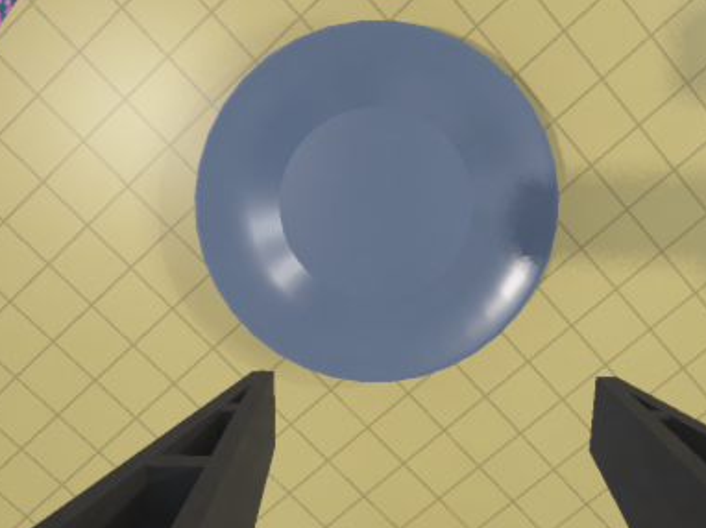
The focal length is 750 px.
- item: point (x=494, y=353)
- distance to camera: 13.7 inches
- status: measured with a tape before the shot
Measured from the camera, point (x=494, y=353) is 13.7 inches away.
